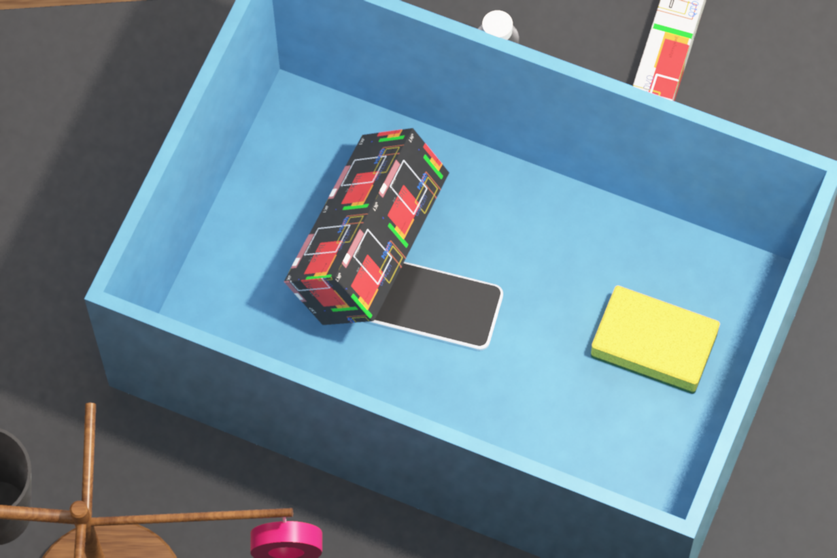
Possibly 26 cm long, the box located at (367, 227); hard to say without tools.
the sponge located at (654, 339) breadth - 8 cm
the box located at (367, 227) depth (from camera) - 284 cm
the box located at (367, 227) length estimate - 21 cm
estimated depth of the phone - 292 cm
